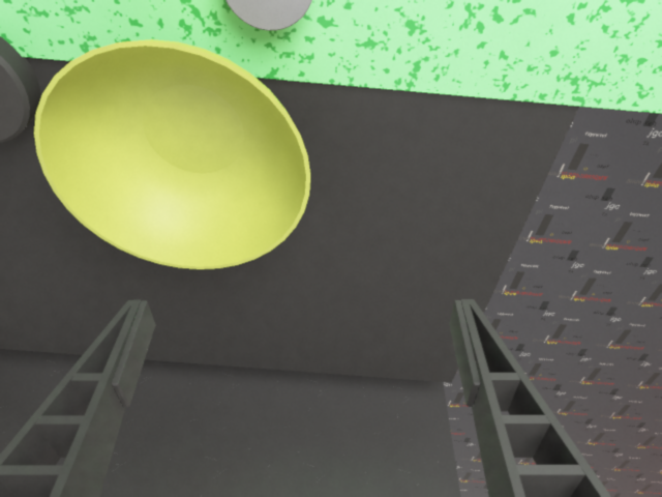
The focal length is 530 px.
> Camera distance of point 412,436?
669 millimeters
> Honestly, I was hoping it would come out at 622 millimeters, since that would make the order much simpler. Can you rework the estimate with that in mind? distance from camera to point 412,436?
669 millimeters
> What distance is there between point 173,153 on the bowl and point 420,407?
465 millimeters
